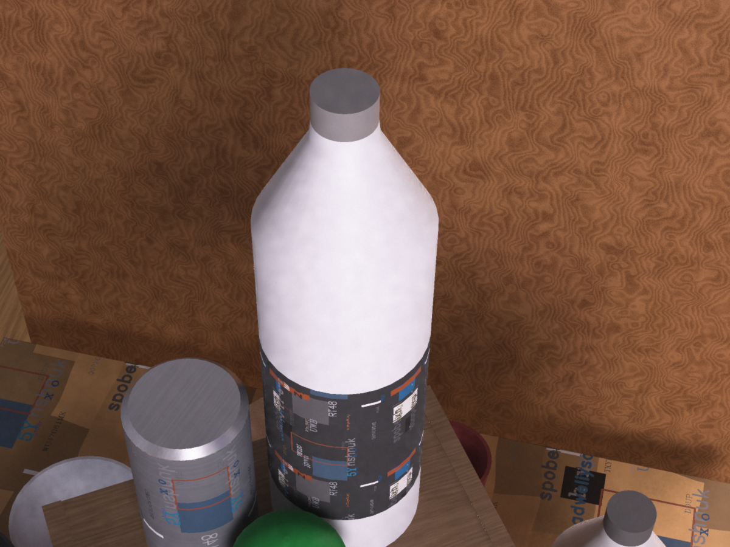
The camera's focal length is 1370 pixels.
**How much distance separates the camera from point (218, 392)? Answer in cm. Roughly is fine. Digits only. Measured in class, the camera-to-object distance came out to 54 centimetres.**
54

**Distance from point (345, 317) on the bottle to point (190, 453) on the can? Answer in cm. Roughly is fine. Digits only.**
9

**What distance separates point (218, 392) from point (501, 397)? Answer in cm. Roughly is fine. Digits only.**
47

